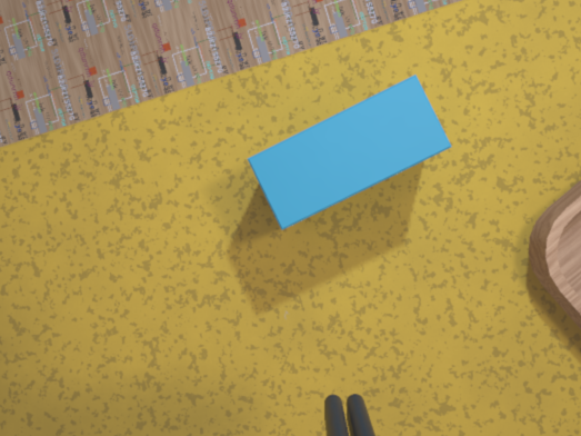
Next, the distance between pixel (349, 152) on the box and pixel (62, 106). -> 1.008 metres
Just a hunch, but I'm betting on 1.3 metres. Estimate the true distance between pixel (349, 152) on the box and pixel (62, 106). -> 1.008 metres
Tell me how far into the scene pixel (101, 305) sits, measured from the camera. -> 0.307 metres
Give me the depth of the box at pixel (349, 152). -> 0.228 metres
